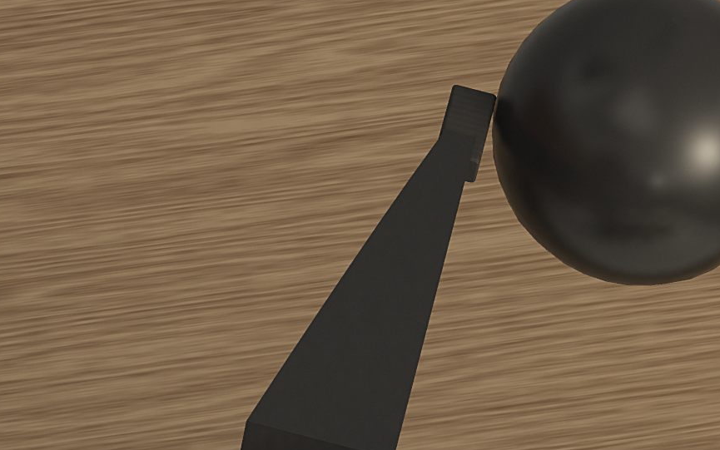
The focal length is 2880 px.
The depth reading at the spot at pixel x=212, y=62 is 251.7 cm.
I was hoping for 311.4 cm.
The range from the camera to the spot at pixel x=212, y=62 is 251.7 cm.
